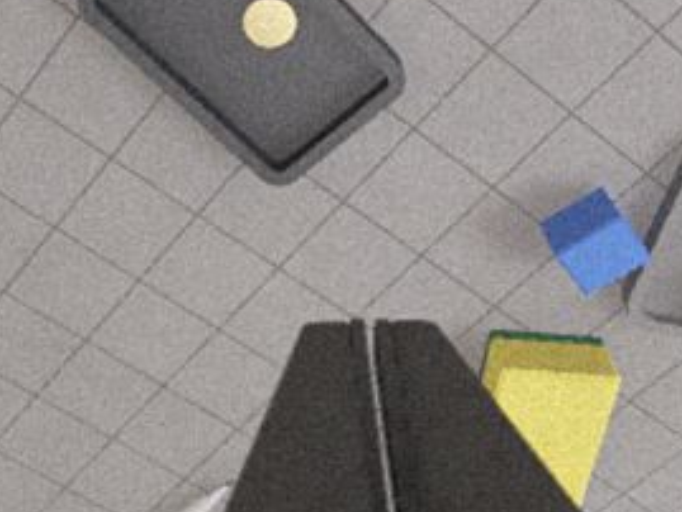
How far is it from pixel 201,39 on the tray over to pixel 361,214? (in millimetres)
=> 114 millimeters.
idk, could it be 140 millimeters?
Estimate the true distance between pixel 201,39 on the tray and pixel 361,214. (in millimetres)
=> 114 millimeters.
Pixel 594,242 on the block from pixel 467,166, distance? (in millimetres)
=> 63 millimeters.
